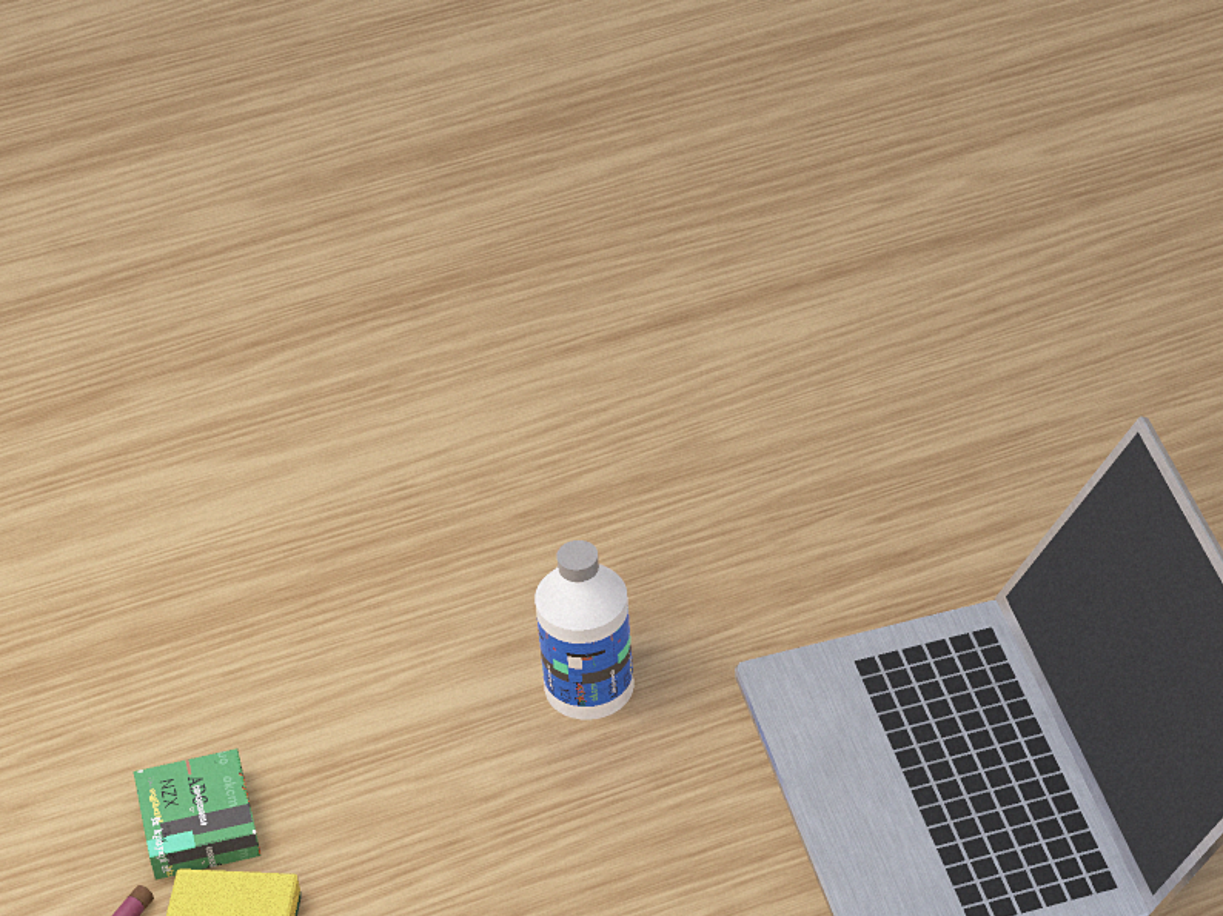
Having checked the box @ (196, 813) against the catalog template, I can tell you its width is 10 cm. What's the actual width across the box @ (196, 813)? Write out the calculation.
True span = 10.0 cm (your figure)
No estimate is needed, so the answer is 10.0 cm.
